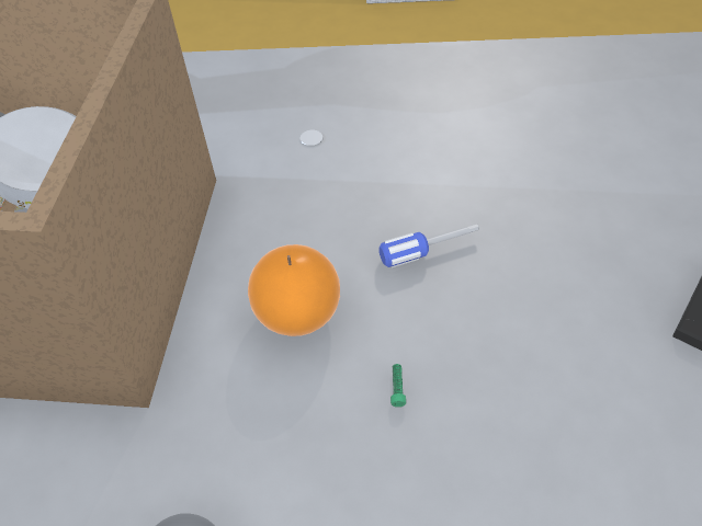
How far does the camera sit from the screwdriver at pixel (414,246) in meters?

0.606 m

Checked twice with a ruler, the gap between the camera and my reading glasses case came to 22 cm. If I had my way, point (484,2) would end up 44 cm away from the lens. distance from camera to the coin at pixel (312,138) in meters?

0.731 m

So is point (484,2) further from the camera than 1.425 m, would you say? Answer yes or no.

yes

